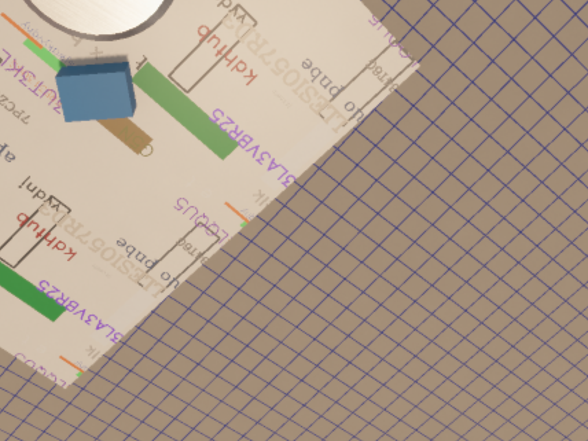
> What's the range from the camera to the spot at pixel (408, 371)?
approximately 59.8 cm
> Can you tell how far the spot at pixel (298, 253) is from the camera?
approximately 54.7 cm
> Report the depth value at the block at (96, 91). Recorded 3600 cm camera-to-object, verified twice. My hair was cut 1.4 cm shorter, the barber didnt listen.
I think there's been a mix-up: it looks like 46.9 cm, not 3600 cm.
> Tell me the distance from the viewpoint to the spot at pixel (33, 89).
approximately 48.6 cm
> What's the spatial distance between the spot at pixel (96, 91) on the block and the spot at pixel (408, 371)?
approximately 29.6 cm
